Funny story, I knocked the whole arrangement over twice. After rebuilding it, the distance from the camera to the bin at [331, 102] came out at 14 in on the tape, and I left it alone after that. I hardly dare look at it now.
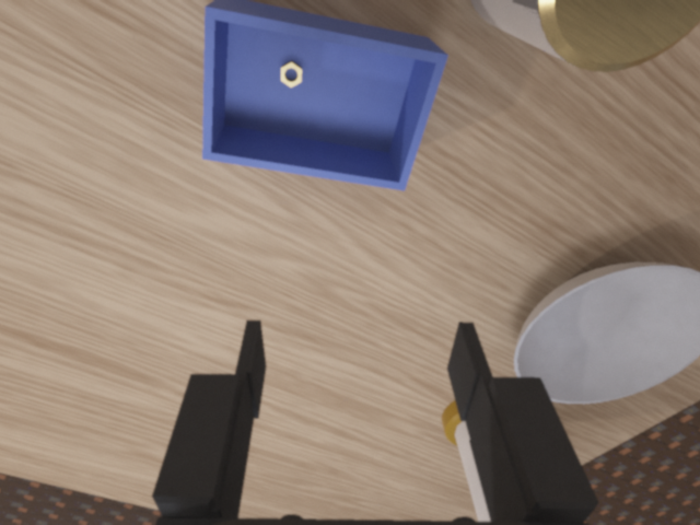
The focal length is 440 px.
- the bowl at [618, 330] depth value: 21 in
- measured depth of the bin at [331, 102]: 14 in
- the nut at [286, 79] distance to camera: 13 in
